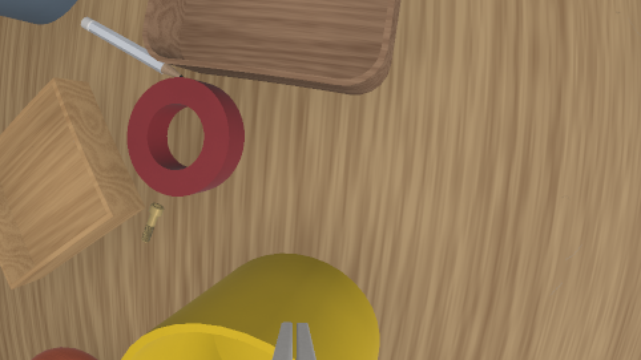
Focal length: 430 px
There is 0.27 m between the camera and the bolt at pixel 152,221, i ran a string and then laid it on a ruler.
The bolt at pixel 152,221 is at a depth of 0.27 m.
